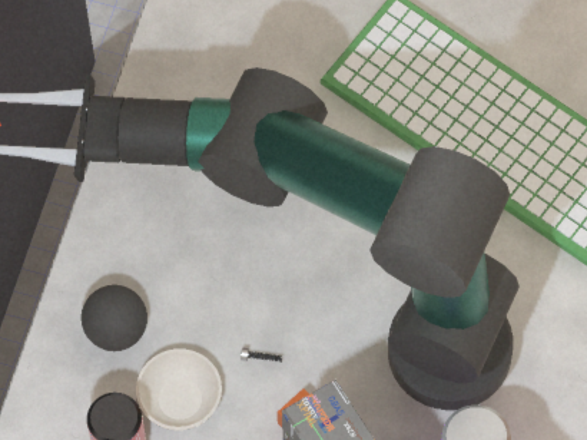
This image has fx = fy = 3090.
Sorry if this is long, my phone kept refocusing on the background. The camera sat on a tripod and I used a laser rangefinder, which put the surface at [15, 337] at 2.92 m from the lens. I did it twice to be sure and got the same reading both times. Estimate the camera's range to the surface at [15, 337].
2.92 m

